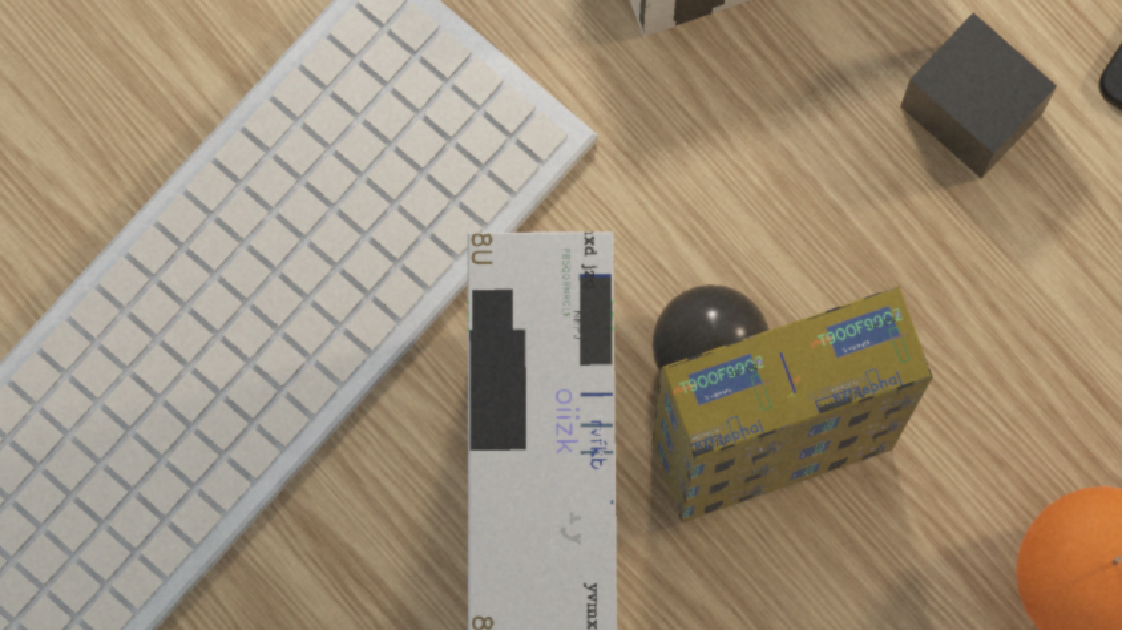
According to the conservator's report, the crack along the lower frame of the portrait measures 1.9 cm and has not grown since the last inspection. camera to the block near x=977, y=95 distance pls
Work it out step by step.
True size ≈ 5.2 cm
Opposite edges: (932, 55), (1022, 135)
Apparent size = √((1022 - 932)² + (135 - 55)²) = 120 px
Focal length ≈ 3500 px
Distance from the camera = focal length × true size / apparent size = 3500 × 5.2 / 120 = 151.7 cm
